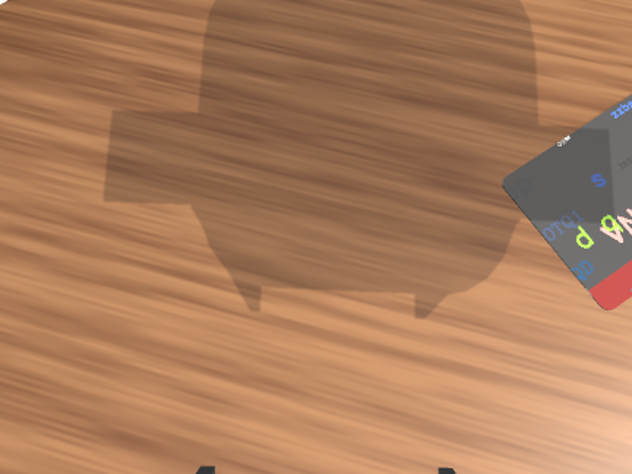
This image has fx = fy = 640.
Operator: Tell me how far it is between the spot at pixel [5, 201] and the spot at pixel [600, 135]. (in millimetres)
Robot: 205 millimeters
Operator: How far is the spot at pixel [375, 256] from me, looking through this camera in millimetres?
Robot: 208 millimeters
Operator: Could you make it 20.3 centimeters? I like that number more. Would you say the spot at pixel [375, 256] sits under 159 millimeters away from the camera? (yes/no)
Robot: no
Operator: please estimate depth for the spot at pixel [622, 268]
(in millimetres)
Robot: 200 millimeters
